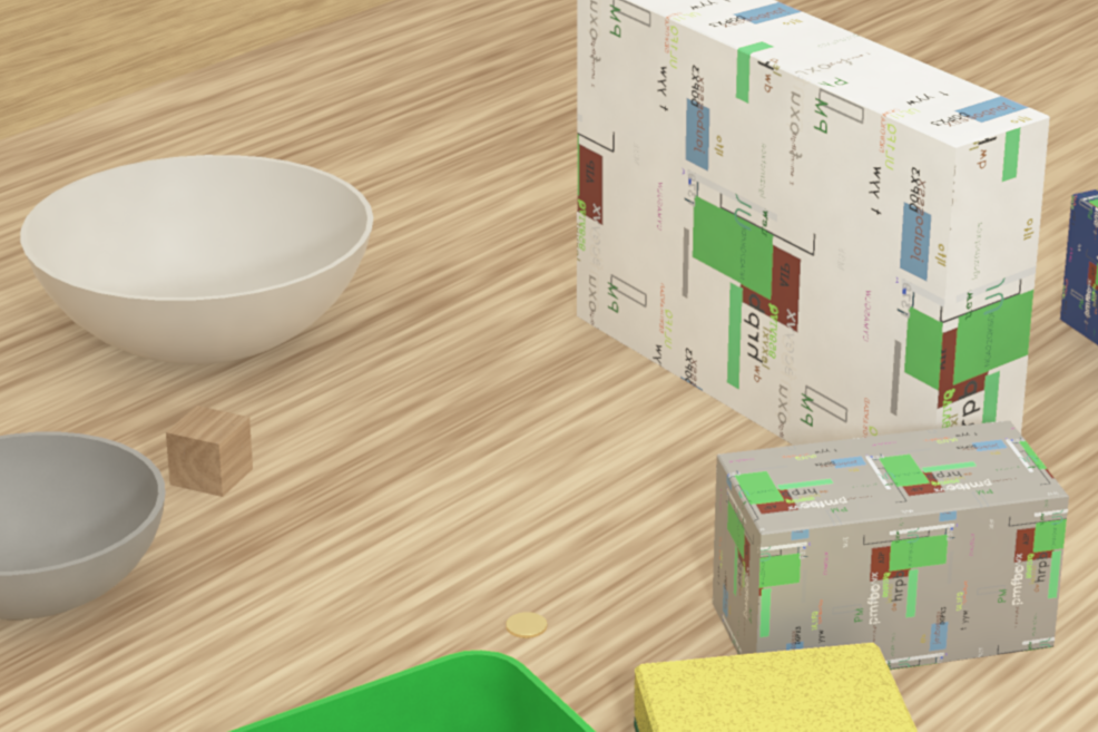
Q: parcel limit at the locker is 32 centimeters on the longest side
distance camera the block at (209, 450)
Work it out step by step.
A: Actual size ≈ 4.3 cm
Endpoints: (166, 441), (252, 460)
Size in the image = sqrt((252 - 166)^2 + (460 - 441)^2) = 88 px
Focal length ≈ 2600 px
Depth = focal length * actual size / size in the image = 2600 * 4.3 / 88 = 127.0 cm
